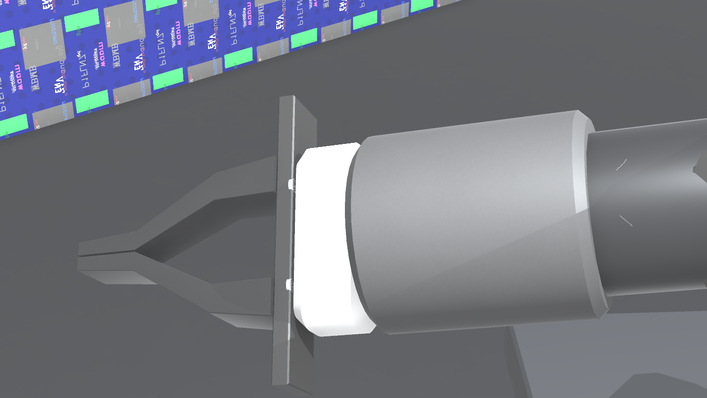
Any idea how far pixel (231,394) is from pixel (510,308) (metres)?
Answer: 1.422 m
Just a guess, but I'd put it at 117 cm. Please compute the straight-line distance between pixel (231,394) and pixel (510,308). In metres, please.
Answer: 1.422 m
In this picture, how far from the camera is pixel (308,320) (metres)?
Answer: 0.365 m
